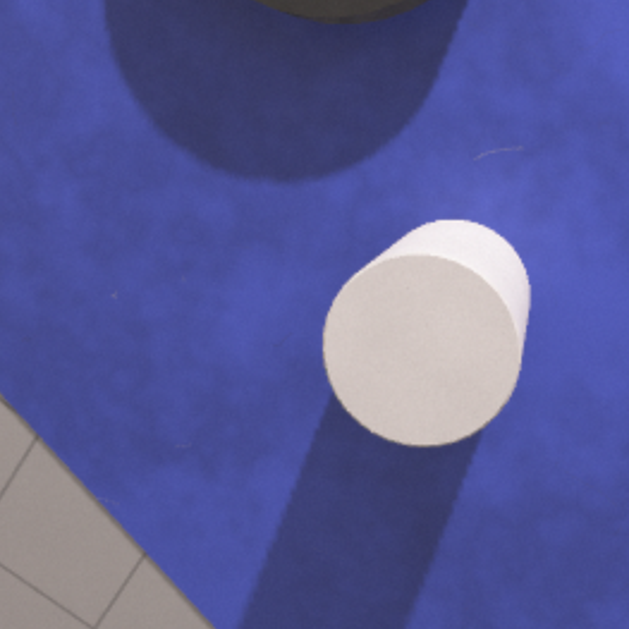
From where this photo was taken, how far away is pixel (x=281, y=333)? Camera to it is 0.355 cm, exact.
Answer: Roughly 0.355 m. The 0.355 cm figure must have the wrong number or unit.
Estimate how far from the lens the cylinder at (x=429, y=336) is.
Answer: approx. 0.26 m
